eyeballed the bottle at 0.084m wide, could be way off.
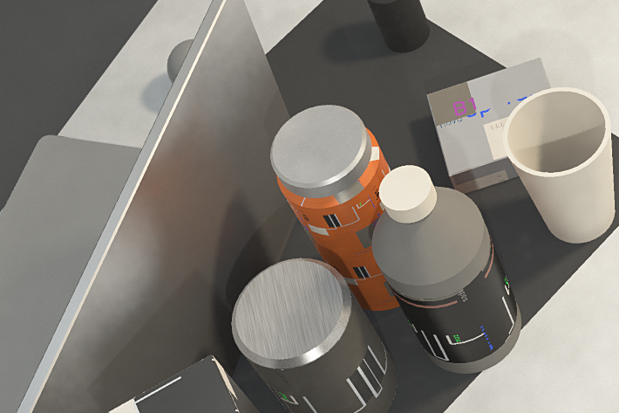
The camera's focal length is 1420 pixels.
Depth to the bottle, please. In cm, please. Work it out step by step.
Actual size ≈ 6.4 cm
Edge pixels: (393, 292), (492, 243)
Apparent size = √((492 - 393)² + (292 - 243)²) = 110 px
Depth = focal length × actual size / apparent size = 1420 × 6.4 / 110 = 82.6 cm
